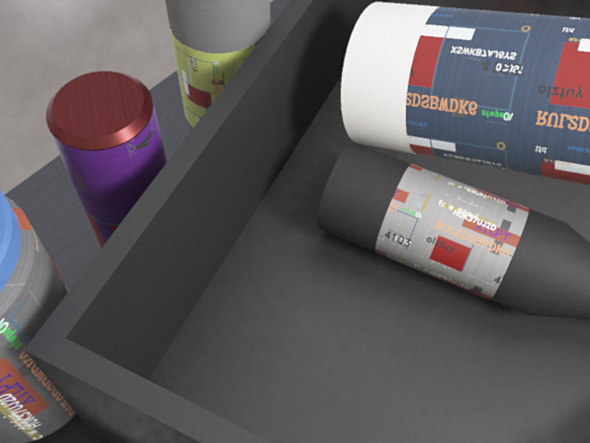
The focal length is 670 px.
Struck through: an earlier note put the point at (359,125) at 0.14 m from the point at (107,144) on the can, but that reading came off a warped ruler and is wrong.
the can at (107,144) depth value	0.32 m.
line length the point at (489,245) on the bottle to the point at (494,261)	0.009 m.
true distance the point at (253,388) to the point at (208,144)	0.146 m.
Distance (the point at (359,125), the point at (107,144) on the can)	0.152 m.
